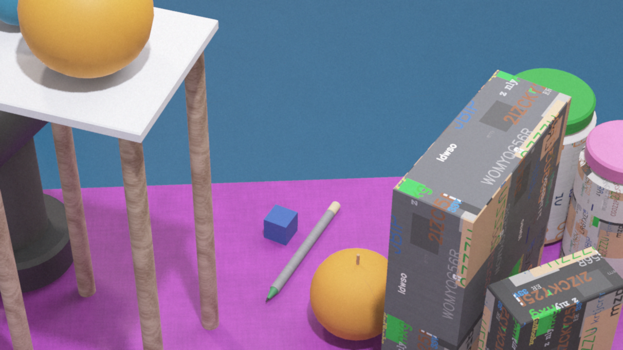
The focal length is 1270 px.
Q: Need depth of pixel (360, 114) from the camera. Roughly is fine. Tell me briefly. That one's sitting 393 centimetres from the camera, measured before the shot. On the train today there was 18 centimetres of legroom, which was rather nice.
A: The camera is 393 centimetres from pixel (360, 114).
